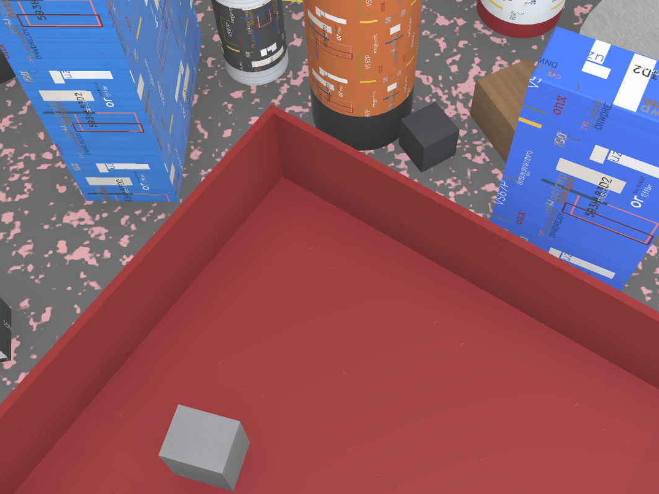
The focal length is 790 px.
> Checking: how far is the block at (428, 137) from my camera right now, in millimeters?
554
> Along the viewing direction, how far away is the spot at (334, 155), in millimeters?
506
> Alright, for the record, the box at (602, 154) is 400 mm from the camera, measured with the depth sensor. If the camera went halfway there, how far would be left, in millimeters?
200
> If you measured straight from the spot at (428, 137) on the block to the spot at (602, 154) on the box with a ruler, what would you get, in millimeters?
150
